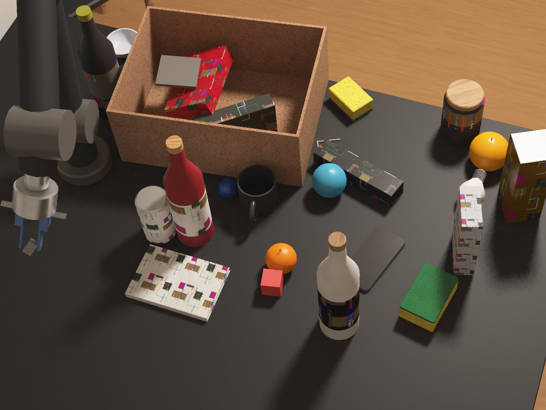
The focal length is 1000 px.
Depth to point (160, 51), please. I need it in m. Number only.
2.3
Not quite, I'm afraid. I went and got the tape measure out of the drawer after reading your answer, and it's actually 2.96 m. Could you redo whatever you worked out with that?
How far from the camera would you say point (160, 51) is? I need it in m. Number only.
2.96
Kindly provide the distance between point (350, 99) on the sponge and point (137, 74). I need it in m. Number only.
0.6
